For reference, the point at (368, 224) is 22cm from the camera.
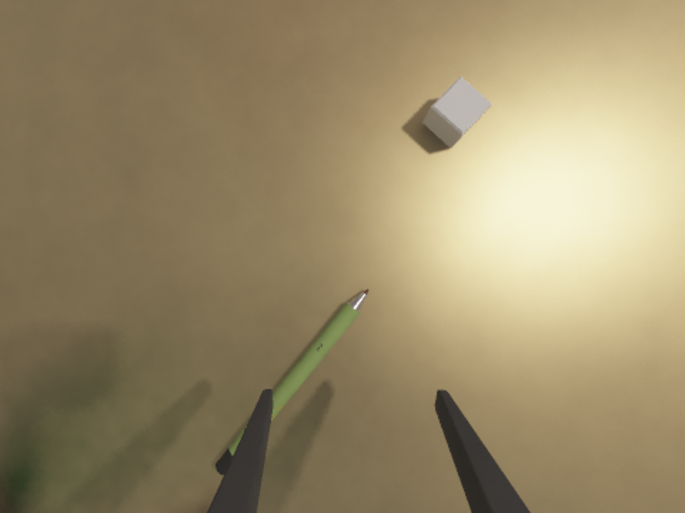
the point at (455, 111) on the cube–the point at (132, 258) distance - 21cm
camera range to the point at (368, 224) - 22cm
